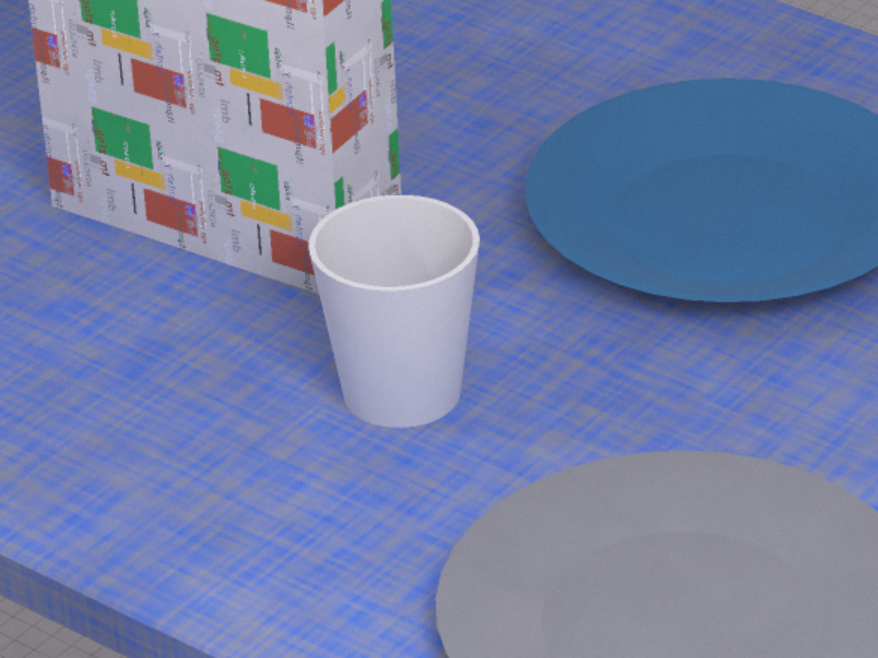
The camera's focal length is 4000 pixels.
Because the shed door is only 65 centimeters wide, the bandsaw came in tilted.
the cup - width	7 centimeters
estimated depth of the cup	185 centimeters
